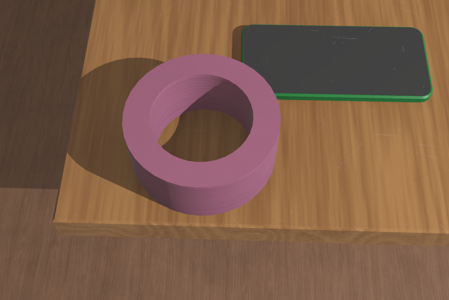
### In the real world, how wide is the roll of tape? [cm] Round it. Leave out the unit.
11

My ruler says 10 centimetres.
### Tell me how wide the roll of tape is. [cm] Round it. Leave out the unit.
10

